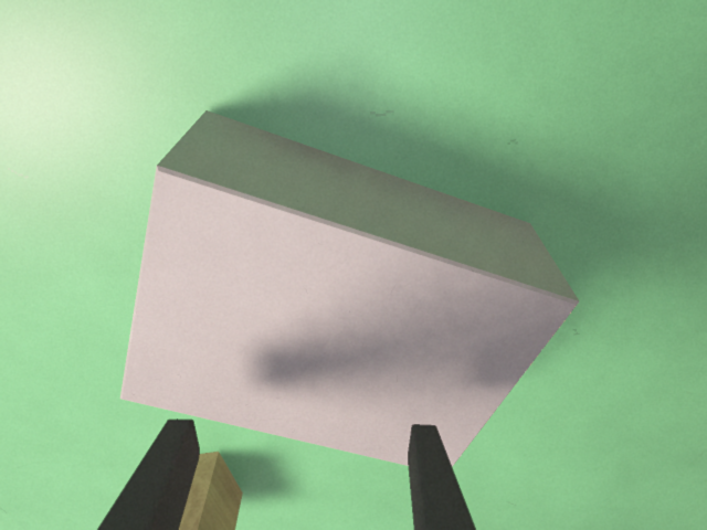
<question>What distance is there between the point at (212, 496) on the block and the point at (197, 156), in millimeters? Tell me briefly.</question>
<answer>roughly 162 millimetres</answer>
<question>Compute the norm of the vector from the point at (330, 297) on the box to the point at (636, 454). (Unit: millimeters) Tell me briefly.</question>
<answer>Somewhere around 191 millimetres.</answer>
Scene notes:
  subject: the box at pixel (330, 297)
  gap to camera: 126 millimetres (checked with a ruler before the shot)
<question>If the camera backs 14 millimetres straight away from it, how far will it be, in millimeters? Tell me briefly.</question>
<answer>Going by the figure you gave, it's 140 millimetres.</answer>
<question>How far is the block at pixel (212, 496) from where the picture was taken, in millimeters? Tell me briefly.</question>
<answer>215 millimetres from the camera.</answer>
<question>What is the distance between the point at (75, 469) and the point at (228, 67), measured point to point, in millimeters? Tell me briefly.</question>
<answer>I get 208 millimetres.</answer>
